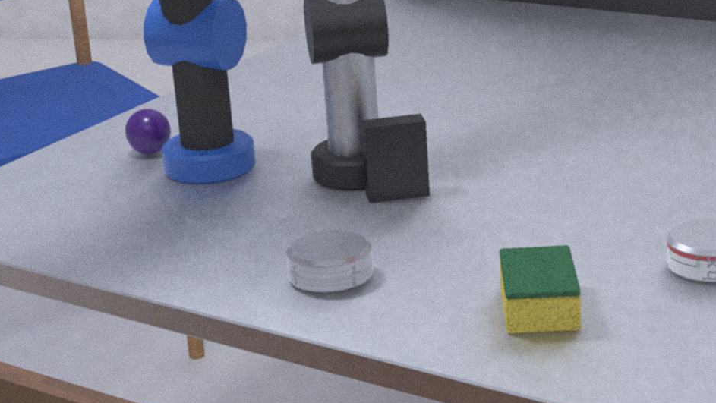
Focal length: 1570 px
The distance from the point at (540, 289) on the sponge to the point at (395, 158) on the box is 0.36 m.
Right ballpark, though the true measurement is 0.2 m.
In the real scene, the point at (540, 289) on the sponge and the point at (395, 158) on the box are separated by 0.2 m, point to point.
